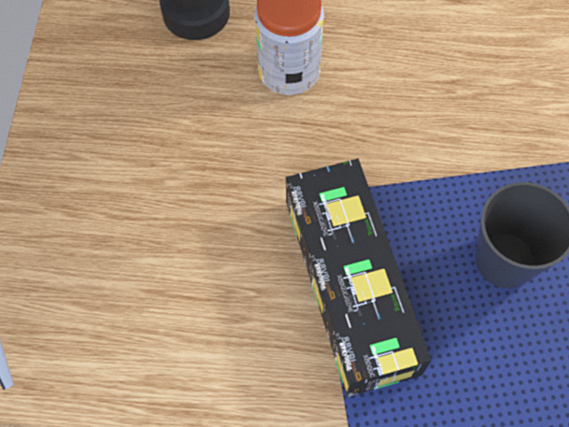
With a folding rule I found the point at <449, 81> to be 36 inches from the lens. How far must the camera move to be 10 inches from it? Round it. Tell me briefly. It works out to 26 inches.
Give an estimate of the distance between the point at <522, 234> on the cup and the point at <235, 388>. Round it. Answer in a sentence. From the point at <522, 234> on the cup to the point at <235, 388> it is 13 inches.
